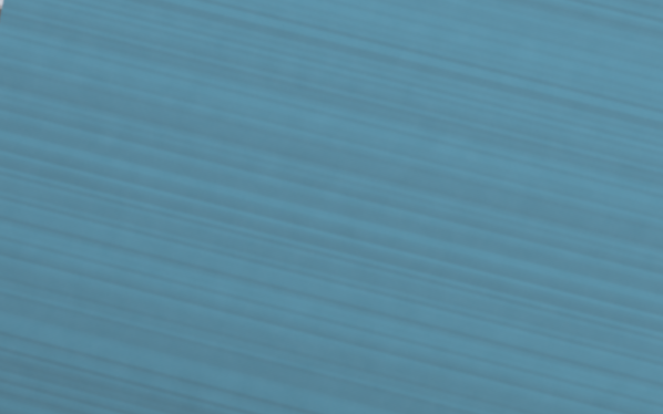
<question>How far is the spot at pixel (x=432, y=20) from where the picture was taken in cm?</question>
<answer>73.7</answer>
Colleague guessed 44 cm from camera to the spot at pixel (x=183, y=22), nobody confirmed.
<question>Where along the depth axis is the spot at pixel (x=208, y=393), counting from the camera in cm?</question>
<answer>77</answer>
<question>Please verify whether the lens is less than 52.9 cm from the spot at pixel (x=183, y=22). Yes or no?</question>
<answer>No.</answer>
